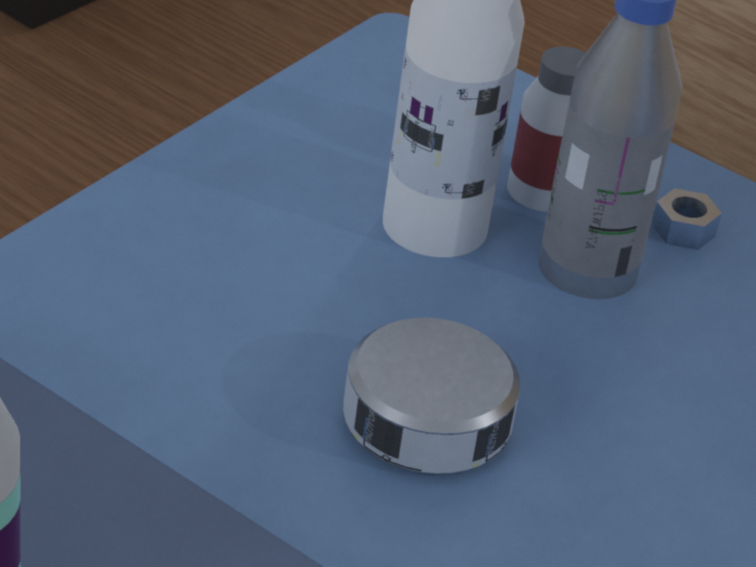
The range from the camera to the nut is 113 centimeters.
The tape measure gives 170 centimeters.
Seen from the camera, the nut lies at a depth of 170 centimeters.
